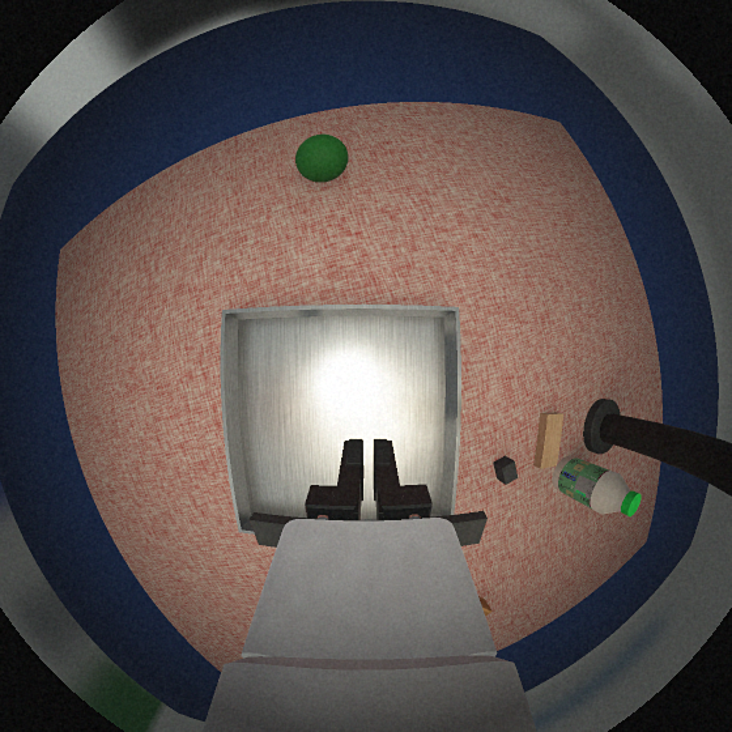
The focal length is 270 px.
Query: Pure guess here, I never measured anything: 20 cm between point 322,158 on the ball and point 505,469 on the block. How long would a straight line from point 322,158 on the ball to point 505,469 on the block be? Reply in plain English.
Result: Looks like 43 cm.
